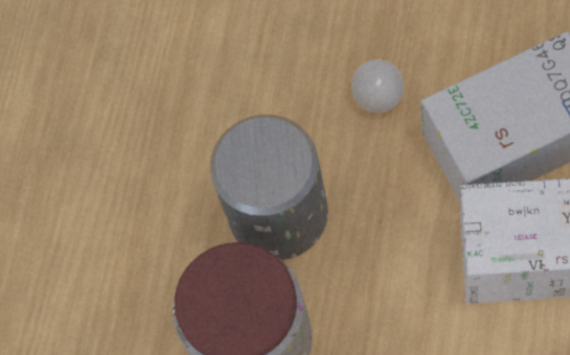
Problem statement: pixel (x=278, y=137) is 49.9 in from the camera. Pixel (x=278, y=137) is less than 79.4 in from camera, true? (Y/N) Y
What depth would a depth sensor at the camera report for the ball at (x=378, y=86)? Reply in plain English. It's 53.6 in away.
